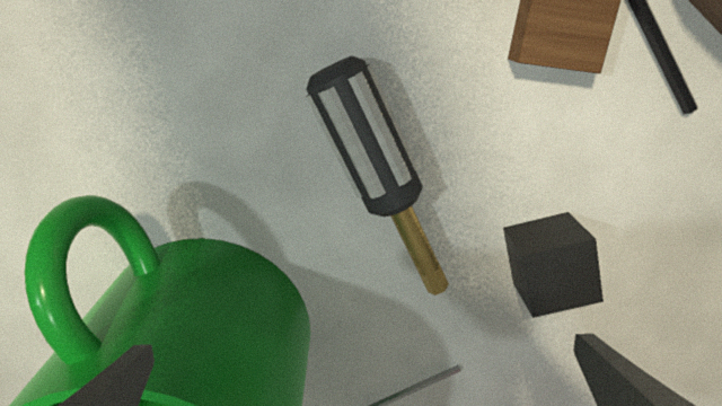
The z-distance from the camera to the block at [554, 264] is 19.5 cm.
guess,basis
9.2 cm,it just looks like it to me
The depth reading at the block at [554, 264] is 19.5 cm.
